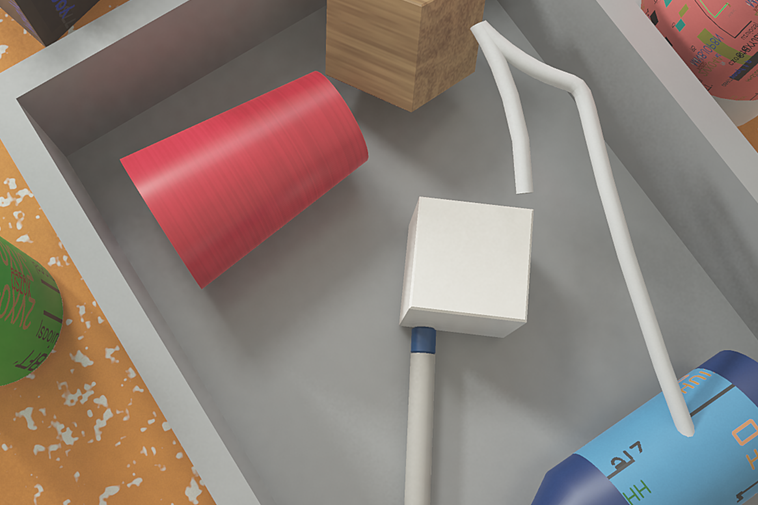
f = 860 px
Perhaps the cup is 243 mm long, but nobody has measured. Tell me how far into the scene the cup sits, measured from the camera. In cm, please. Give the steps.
Physical size ~ 9.6 cm
Edges: (159, 225), (347, 107)
Size in the image = sqrt((347 - 159)**2 + (225 - 107)**2) = 222 px
Depth = focal length * physical size / size in the image = 860 * 9.6 / 222 = 37.2 cm
